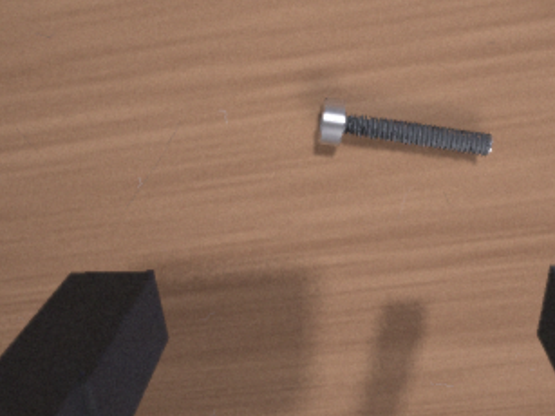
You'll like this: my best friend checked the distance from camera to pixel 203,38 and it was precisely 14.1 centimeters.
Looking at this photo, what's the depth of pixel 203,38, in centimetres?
14.1

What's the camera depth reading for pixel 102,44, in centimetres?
14.6

